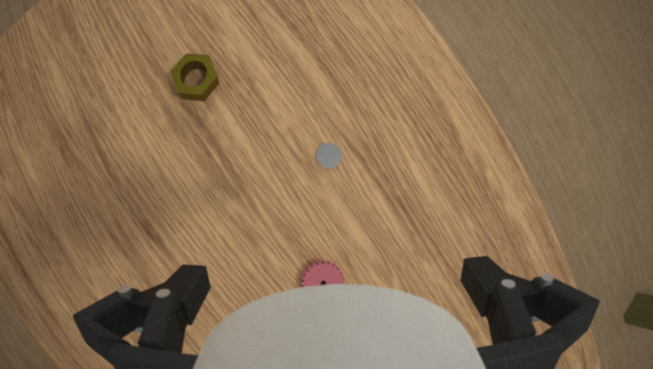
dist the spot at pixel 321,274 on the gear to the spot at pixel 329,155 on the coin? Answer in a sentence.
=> Between the spot at pixel 321,274 on the gear and the spot at pixel 329,155 on the coin, the distance is 109 mm.
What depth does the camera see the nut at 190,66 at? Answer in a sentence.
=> The z-distance from the camera to the nut at 190,66 is 282 mm.
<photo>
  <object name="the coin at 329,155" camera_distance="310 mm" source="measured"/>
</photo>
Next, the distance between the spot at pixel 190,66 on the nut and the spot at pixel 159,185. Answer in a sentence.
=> The spot at pixel 190,66 on the nut and the spot at pixel 159,185 are 112 mm apart.
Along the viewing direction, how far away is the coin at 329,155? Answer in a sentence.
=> Seen from the camera, the coin at 329,155 lies at a depth of 310 mm.
